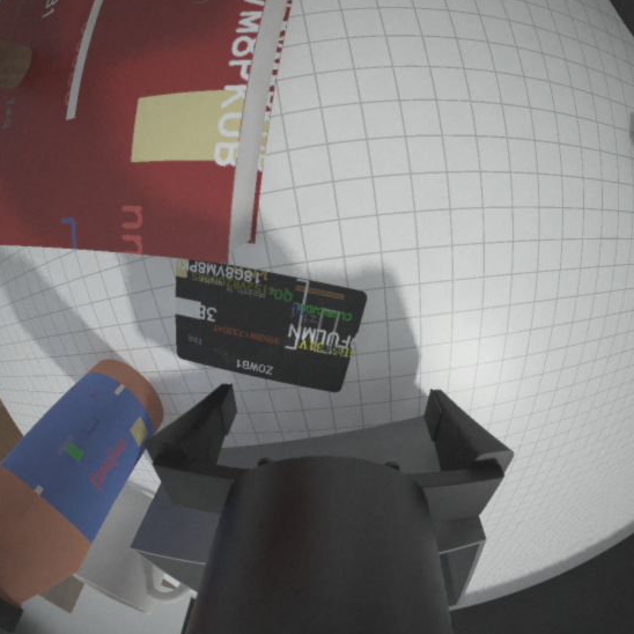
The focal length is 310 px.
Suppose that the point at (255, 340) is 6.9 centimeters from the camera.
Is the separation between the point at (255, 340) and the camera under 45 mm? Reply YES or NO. NO
